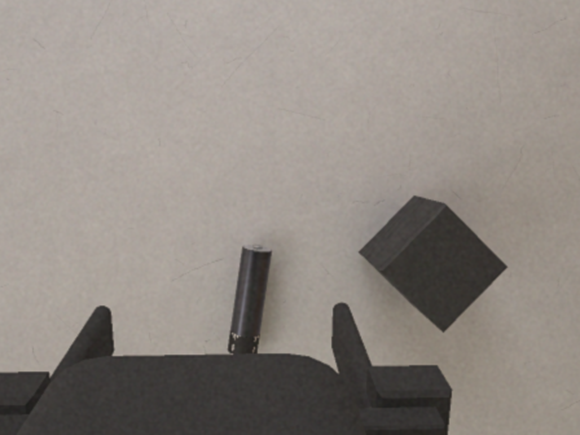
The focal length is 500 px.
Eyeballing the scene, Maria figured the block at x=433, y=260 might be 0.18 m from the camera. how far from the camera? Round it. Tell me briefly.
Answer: Roughly 0.21 m from the viewpoint.
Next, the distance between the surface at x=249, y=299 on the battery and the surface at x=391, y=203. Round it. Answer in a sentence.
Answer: That's roughly 0.08 m.
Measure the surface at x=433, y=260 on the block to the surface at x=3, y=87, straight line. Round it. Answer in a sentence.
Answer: The distance is about 0.21 m.
